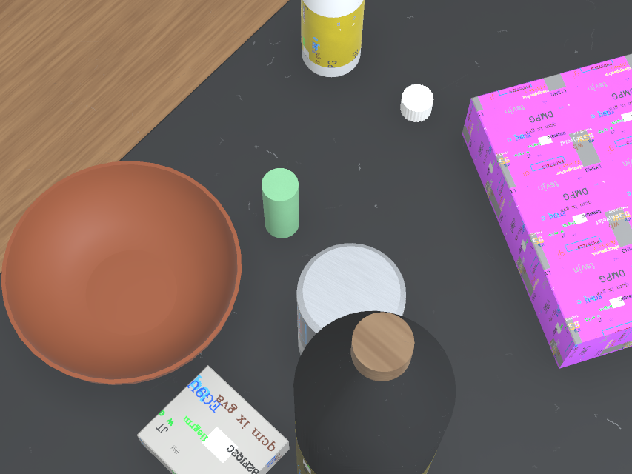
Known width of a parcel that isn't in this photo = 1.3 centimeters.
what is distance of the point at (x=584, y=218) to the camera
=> 85.7 centimeters
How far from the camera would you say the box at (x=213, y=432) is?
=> 82.5 centimeters
